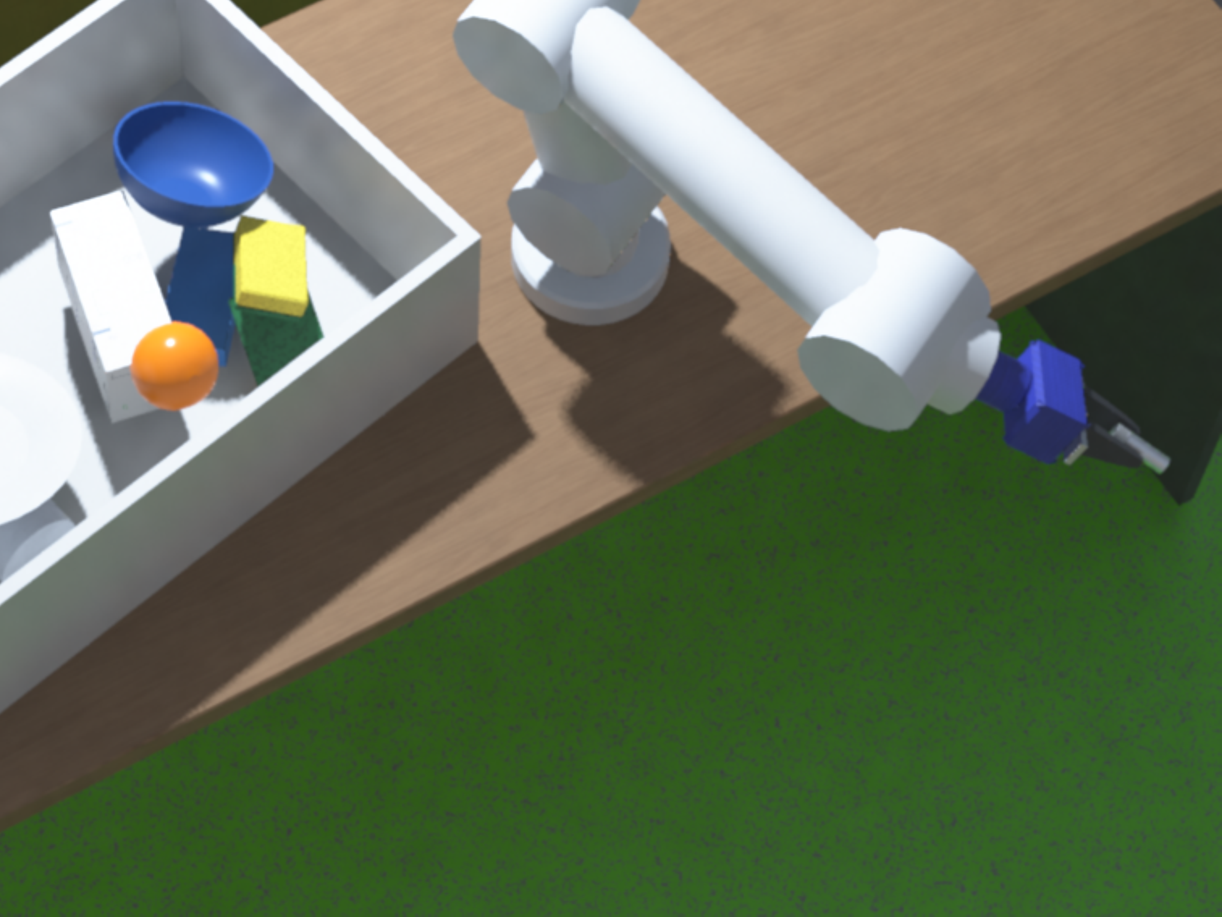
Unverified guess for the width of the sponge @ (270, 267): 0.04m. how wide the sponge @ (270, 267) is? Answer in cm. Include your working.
Distance ≈ 271.1 cm
Endpoints: (233, 268), (306, 268)
Size in pixels = 306 - 233 = 73 px
Focal length ≈ 3230 px
Real size = distance * size in pixels / focal length = 271.1 * 73 / 3230 = 6.1 cm
